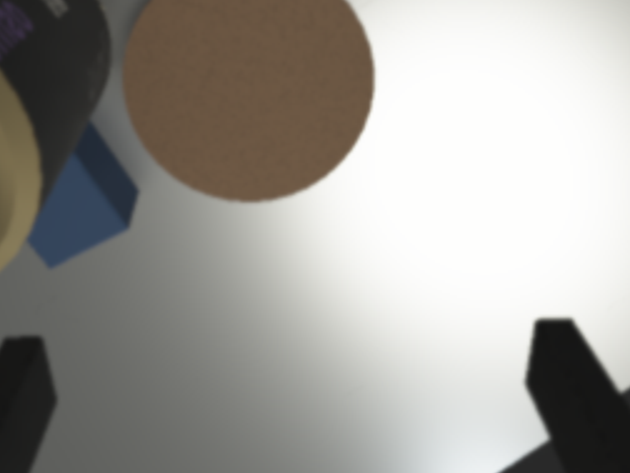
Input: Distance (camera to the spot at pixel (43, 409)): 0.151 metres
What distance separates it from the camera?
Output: 0.151 metres
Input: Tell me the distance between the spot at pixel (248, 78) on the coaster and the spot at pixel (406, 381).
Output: about 0.184 metres
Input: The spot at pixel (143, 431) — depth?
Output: about 0.386 metres
